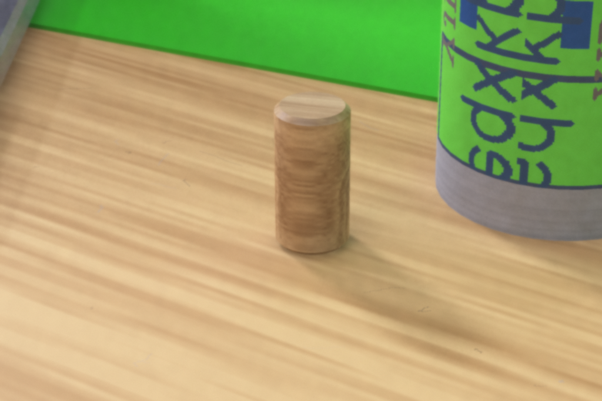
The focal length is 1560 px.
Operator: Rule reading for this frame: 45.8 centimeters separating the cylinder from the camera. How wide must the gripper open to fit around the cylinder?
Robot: 2.2 centimeters
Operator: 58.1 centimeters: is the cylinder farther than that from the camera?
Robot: no
